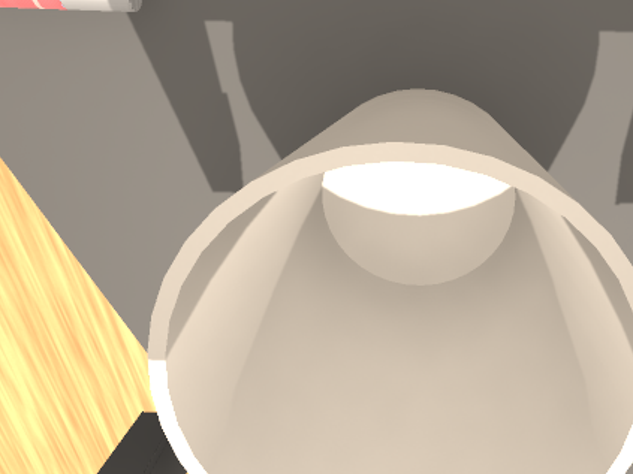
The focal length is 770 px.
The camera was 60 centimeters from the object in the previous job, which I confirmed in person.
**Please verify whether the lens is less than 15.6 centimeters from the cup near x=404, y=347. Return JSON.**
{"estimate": false}

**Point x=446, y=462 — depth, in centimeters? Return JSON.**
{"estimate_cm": 16.6}

